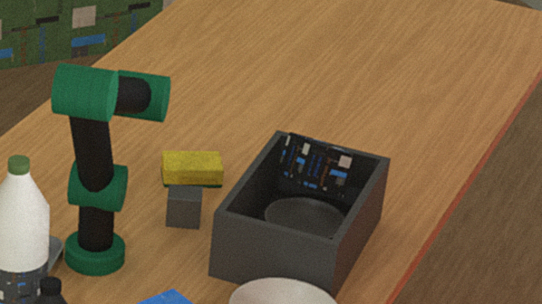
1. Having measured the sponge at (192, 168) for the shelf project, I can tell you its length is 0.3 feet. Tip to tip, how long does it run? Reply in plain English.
0.3 feet.
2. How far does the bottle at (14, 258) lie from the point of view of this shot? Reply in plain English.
The camera is 5.7 feet from the bottle at (14, 258).
